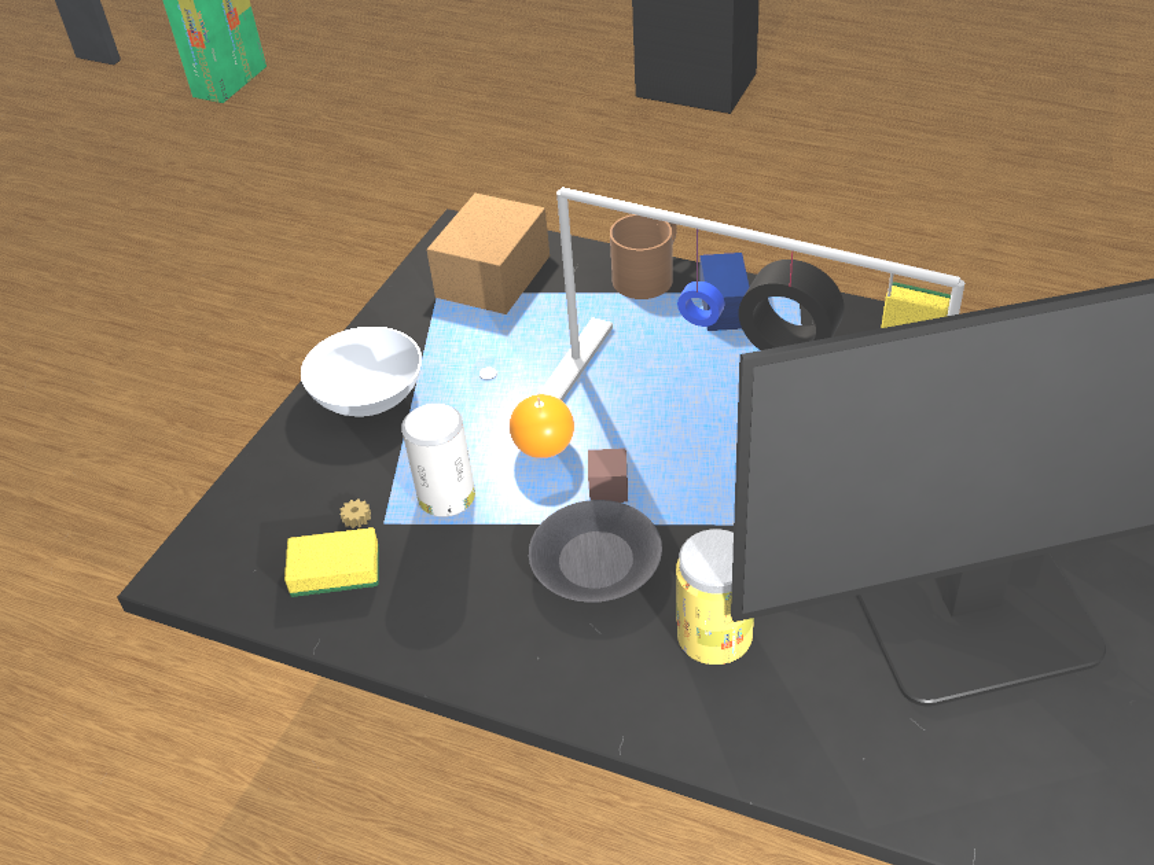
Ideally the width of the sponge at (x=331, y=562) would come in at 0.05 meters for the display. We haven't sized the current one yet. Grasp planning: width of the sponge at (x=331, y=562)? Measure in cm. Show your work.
Depth ≈ 136.1 cm
Opposite edges: (328, 533), (335, 590)
Size in the image = sqrt((335 - 328)^2 + (590 - 533)^2) = 57 px
Focal length ≈ 1260 px
True size = depth * size in the image / focal length = 136.1 * 57 / 1260 = 6.2 cm
